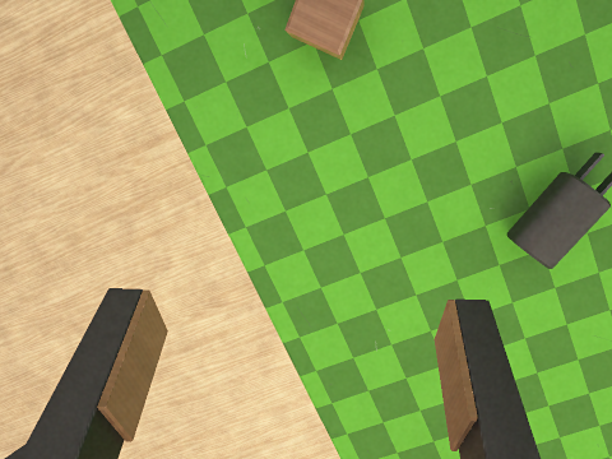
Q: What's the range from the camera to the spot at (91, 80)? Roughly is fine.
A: 117 cm
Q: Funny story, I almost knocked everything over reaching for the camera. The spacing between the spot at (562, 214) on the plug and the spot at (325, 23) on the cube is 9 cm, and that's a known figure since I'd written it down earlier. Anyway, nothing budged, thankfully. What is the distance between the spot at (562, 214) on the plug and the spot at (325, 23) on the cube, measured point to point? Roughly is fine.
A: 9 cm
